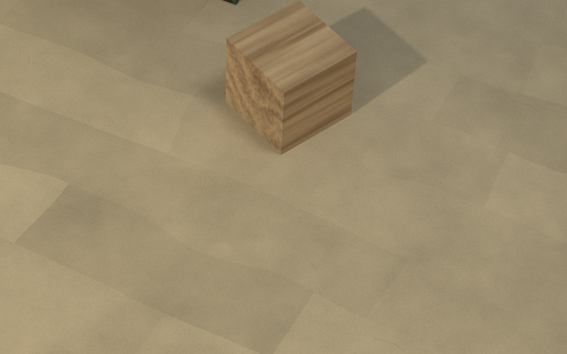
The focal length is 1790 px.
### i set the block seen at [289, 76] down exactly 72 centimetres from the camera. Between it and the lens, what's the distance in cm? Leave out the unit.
72

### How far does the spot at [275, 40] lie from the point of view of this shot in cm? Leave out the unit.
73.3

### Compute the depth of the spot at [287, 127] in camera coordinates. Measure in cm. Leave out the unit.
73.2

